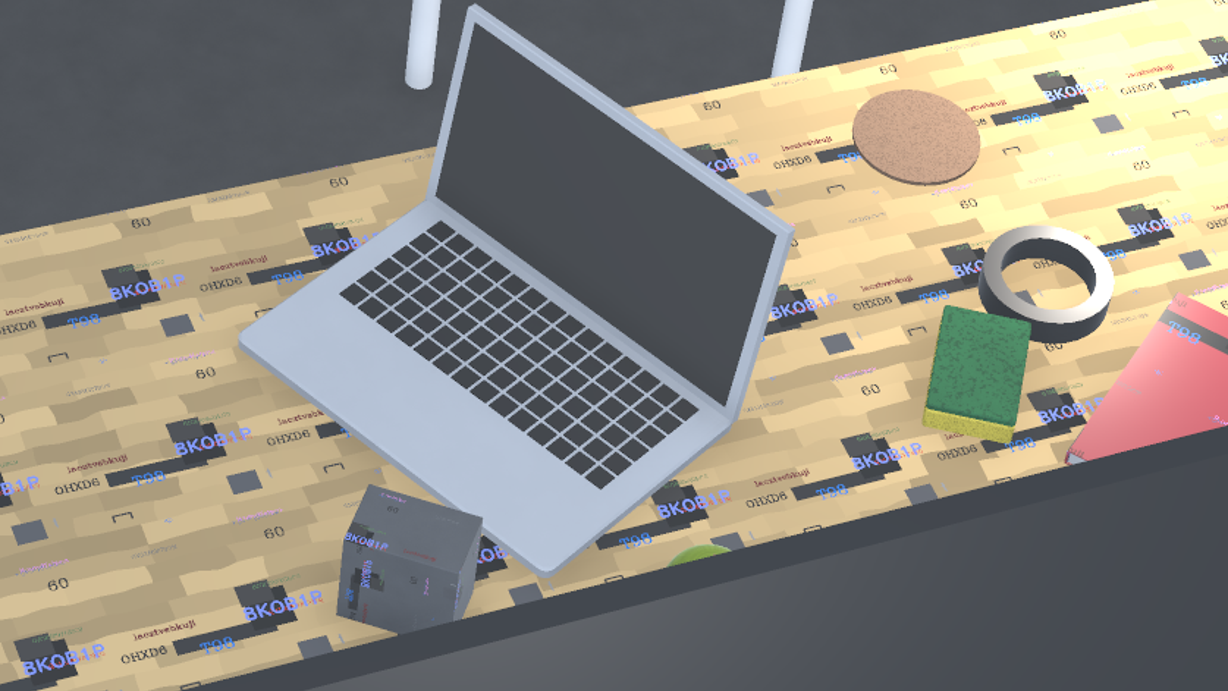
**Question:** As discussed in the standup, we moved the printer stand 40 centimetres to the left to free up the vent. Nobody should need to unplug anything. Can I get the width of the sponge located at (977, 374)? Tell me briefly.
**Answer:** Around 7 centimetres, I'd say.

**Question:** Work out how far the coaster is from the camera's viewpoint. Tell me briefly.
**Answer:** The depth is 330 centimetres.

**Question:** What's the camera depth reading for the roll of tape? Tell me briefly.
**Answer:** 323 centimetres.

